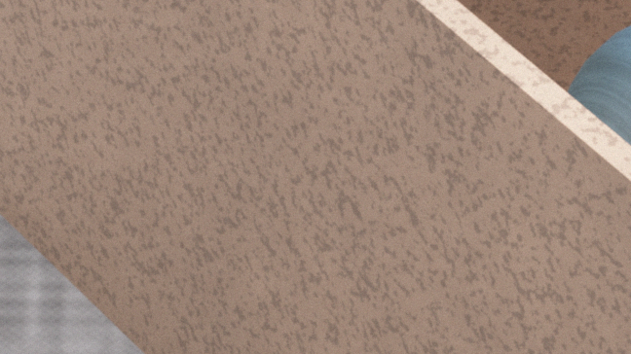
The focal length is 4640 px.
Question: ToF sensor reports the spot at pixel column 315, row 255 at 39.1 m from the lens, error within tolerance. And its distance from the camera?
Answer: That 39.1 m doesn't fit this picture. I'd estimate 39.1 in.

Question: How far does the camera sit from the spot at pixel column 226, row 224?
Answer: 40.2 in

